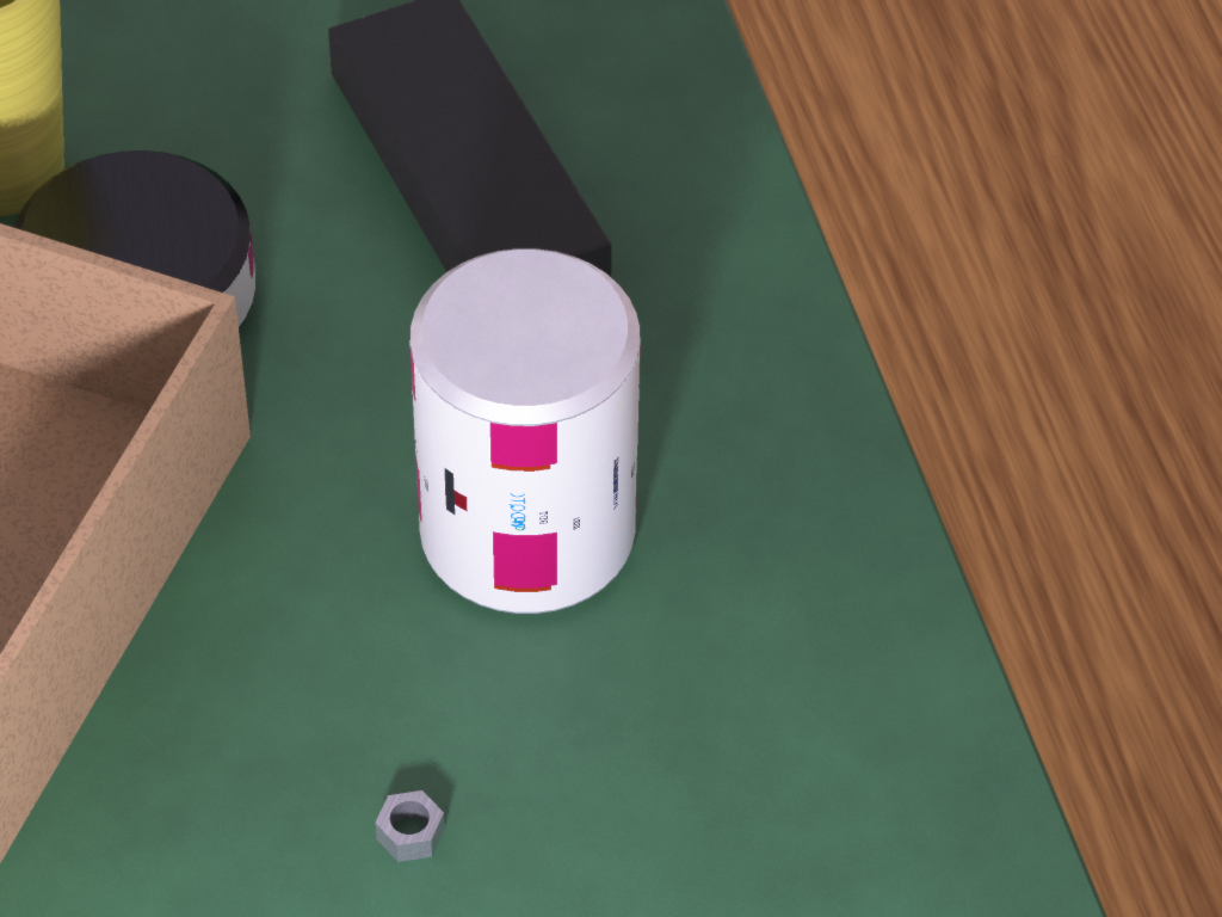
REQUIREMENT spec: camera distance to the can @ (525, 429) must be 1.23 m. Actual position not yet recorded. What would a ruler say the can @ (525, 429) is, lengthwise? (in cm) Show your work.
Depth ~ 117.3 cm
Edges: (525, 248), (525, 613)
Apparent span = 613 - 248 = 365 px
Focal length ~ 3540 px
True span = depth * apparent span / focal length = 117.3 * 365 / 3540 = 12.1 cm
